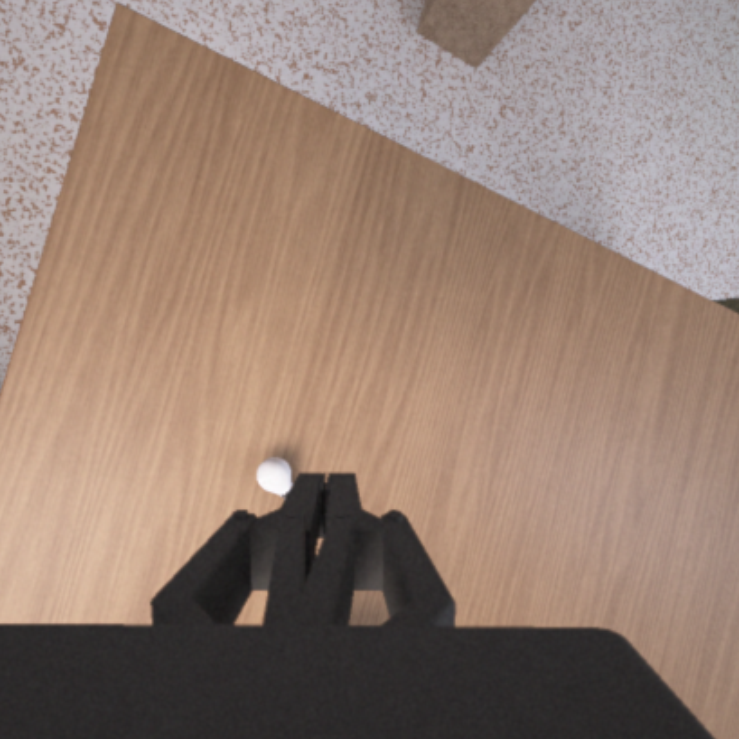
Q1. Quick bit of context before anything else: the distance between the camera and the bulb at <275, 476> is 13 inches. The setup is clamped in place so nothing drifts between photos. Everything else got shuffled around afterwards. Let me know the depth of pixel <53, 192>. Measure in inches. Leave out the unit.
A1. 36.1

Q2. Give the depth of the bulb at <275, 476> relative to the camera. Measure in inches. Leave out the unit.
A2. 13

